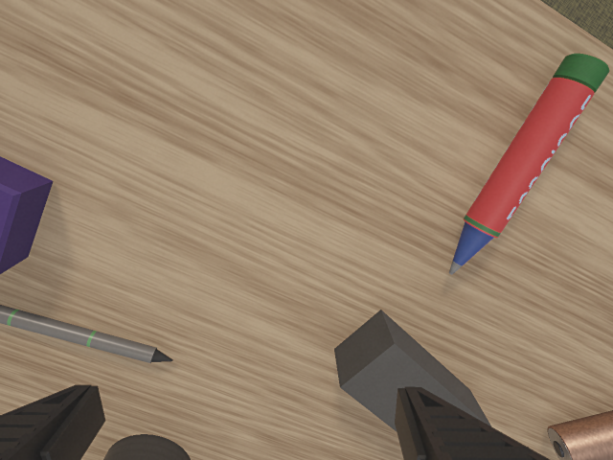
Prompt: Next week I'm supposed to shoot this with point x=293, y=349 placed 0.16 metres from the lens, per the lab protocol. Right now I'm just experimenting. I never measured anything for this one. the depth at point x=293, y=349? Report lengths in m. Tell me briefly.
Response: Around 0.177 metres.

